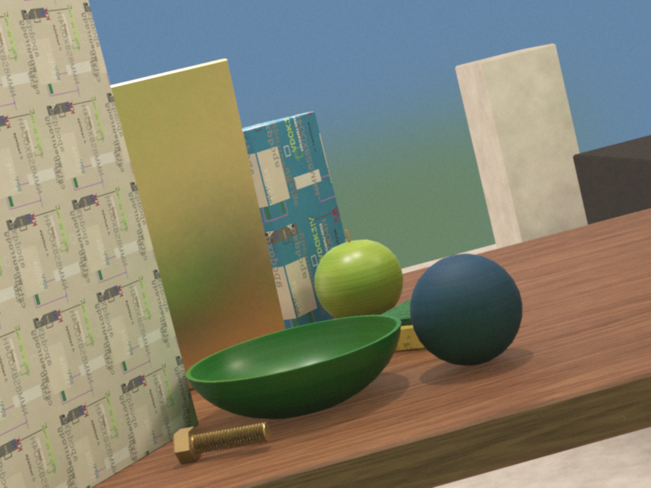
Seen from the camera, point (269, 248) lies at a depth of 1117 millimeters.
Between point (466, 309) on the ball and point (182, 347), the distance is 253 millimeters.
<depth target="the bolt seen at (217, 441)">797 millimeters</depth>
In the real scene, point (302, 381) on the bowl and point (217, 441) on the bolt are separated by 61 millimeters, point to point.
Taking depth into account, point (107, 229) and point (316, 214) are 344 millimeters apart.
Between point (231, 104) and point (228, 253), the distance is 110 millimeters.
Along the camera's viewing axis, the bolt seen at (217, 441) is 797 millimeters out.
